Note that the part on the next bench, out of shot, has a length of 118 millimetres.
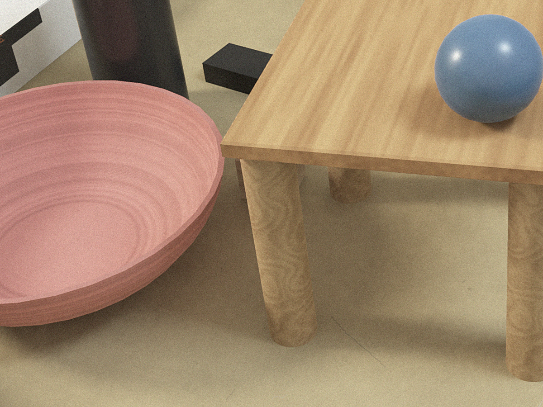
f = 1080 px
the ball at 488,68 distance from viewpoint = 379 millimetres
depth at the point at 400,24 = 474 millimetres
